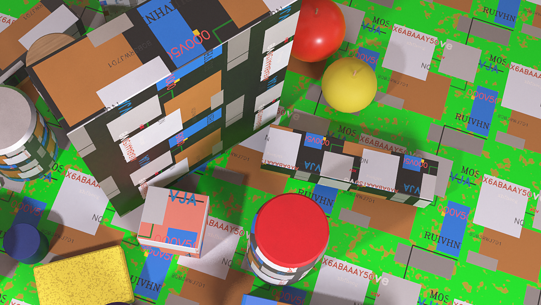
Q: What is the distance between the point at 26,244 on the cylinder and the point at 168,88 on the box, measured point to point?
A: Around 29 centimeters, point to point.
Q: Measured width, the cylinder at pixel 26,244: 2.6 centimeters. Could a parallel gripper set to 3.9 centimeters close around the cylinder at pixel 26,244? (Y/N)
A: Y.
